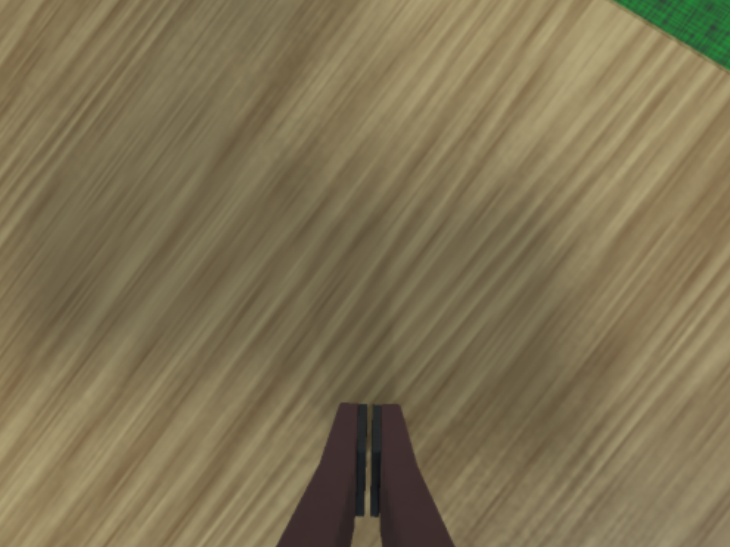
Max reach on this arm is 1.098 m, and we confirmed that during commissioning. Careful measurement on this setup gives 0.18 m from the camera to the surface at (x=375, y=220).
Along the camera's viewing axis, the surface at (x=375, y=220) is 0.18 m out.
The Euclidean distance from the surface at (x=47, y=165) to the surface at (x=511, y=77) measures 0.144 m.
